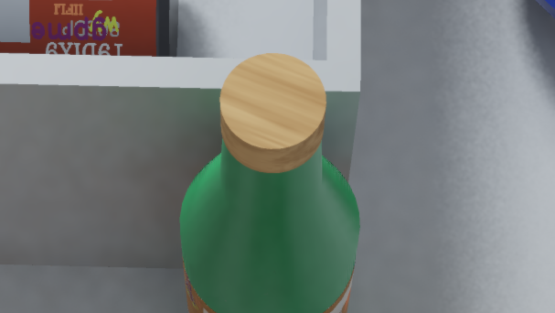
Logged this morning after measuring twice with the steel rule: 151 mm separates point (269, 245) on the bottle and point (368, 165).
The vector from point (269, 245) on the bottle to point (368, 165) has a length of 151 mm.
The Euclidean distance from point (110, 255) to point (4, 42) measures 72 mm.
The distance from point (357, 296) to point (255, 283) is 122 mm.
